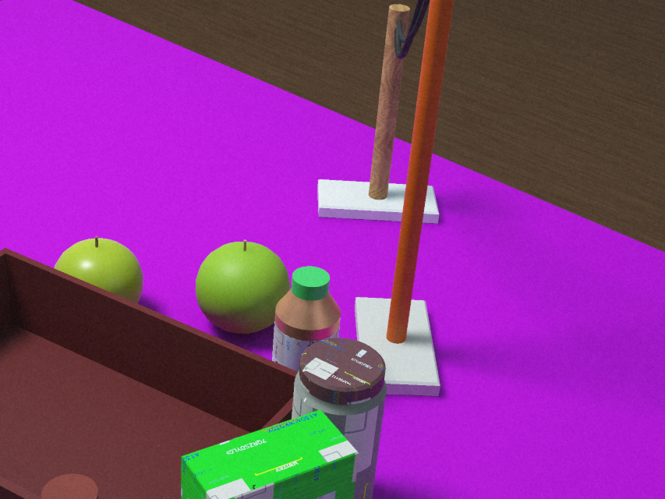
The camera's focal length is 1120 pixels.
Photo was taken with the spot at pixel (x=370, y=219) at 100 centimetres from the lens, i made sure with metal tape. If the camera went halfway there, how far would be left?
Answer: Going by the figure you gave, it's 50 centimetres.
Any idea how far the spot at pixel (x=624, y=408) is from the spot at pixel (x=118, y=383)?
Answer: 36.2 centimetres
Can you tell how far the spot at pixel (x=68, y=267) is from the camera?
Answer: 80.5 centimetres.
